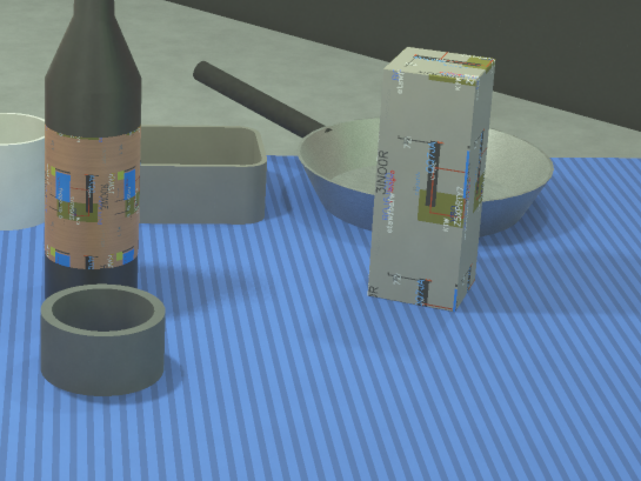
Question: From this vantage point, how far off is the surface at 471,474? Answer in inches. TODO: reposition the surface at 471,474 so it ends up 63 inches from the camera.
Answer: Estimated at 47 inches.

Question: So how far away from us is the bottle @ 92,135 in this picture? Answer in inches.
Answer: The bottle @ 92,135 sits about 53 inches away.

